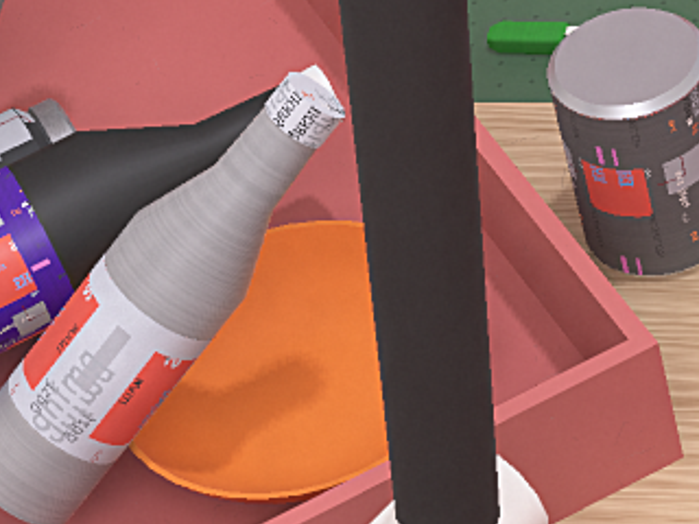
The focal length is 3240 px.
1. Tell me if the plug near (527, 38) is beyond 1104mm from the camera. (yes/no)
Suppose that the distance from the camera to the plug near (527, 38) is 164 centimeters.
yes
